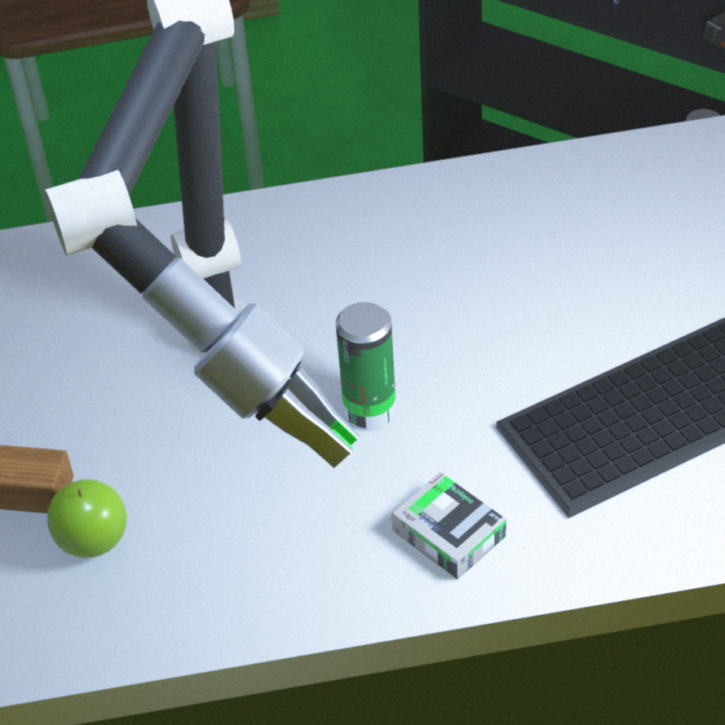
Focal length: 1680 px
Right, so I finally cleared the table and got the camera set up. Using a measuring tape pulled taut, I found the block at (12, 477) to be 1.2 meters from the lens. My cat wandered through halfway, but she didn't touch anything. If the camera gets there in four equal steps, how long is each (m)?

0.3 m

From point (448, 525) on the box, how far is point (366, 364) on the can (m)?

0.13 m

